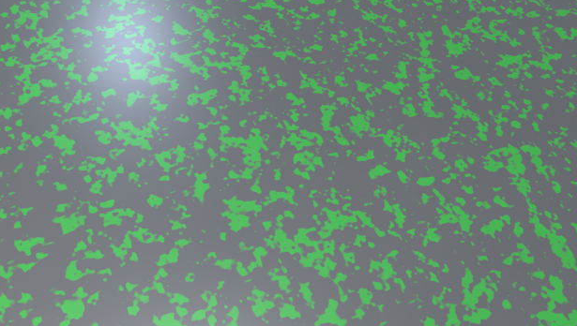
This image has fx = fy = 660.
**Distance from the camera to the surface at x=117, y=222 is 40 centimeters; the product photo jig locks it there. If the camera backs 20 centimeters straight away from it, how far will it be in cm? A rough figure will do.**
60 centimeters

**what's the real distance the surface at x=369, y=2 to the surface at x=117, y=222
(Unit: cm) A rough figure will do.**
29 centimeters

